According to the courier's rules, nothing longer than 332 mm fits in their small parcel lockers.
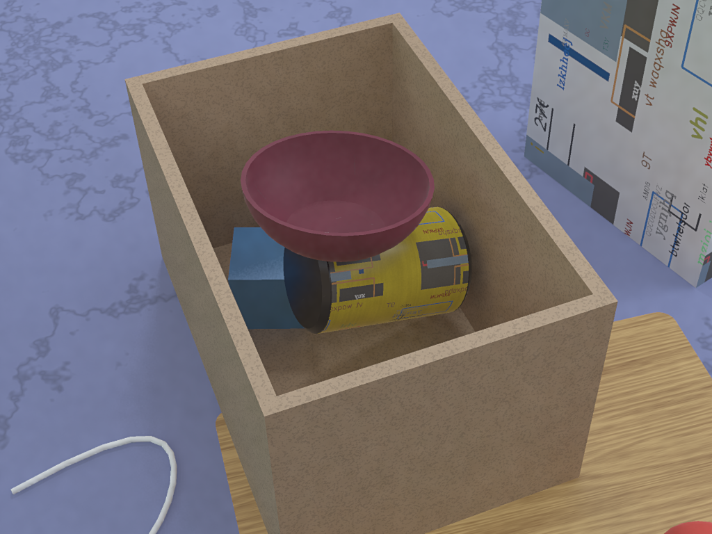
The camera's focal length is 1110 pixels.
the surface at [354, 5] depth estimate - 1106 mm
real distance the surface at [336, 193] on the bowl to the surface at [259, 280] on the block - 88 mm
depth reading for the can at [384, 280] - 716 mm
